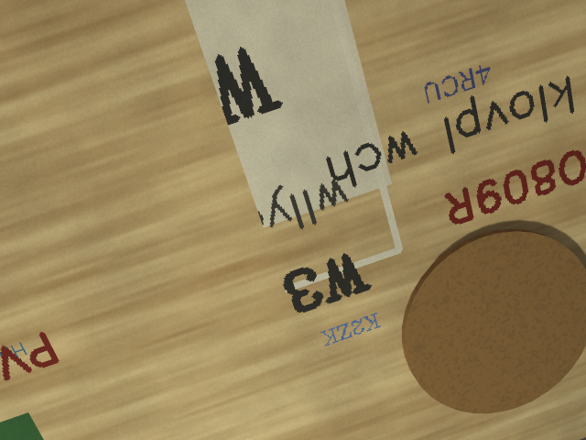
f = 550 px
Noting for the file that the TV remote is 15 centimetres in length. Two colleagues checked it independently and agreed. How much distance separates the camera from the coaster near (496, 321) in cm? 26
